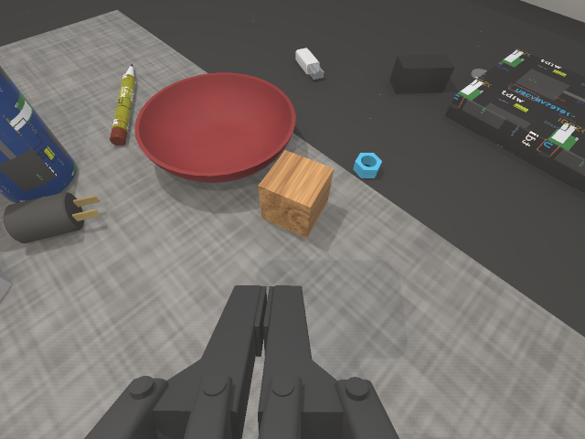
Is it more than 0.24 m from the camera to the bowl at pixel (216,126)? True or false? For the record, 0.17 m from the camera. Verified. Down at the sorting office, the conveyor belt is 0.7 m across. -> false
